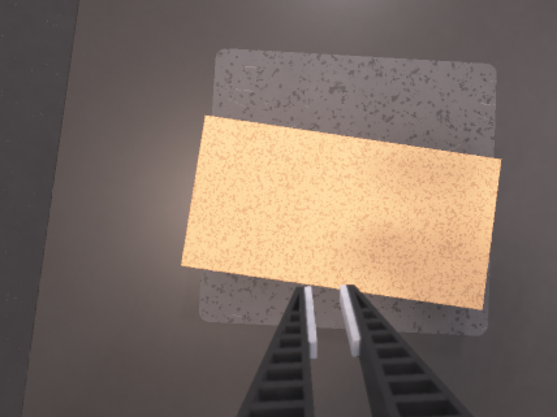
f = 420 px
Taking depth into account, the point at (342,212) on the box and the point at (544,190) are 21 cm apart.
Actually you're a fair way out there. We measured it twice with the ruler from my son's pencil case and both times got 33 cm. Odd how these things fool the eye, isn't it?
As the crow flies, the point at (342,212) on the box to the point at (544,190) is 33 cm.
